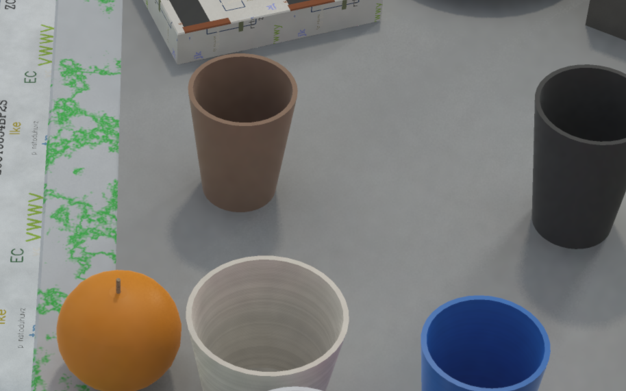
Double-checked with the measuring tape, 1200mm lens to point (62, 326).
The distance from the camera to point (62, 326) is 1200mm.
